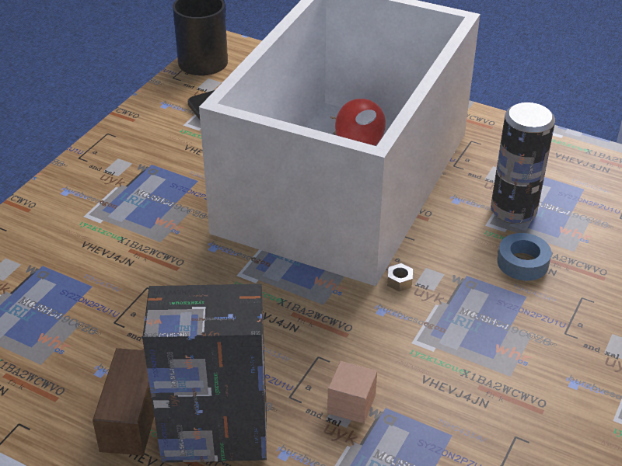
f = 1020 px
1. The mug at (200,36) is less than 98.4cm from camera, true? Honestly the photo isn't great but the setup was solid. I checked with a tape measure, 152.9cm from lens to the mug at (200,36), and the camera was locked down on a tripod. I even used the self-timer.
No.
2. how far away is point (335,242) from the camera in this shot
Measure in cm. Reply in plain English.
121.1cm from the camera.
